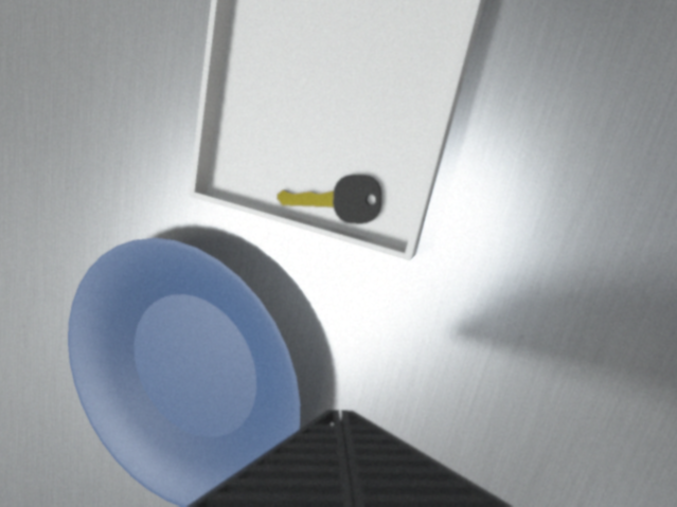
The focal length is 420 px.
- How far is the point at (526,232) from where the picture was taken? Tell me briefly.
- 15.5cm or so.
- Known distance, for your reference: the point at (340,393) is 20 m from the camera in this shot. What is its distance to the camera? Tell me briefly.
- It looks closer to 19.5cm, so I'd double-check that 20 m.
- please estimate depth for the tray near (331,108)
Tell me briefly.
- 17cm from the camera.
